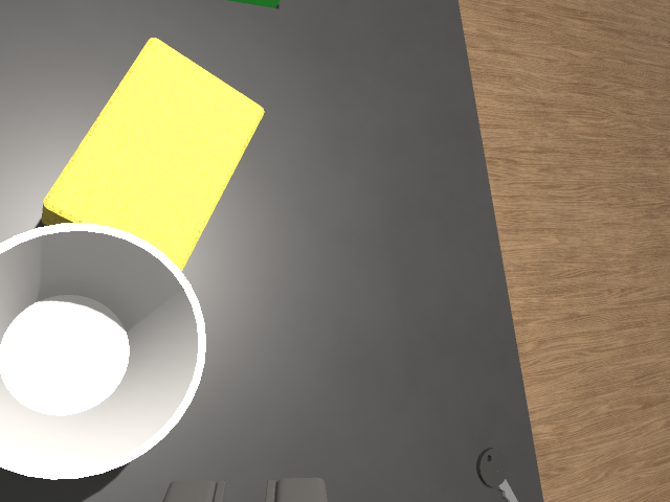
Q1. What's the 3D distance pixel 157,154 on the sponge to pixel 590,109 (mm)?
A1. 1906

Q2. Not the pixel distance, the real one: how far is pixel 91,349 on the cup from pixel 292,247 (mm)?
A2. 122

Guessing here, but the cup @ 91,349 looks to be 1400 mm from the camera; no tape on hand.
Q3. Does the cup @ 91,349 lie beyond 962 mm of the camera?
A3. No

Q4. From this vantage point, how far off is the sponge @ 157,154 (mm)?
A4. 278

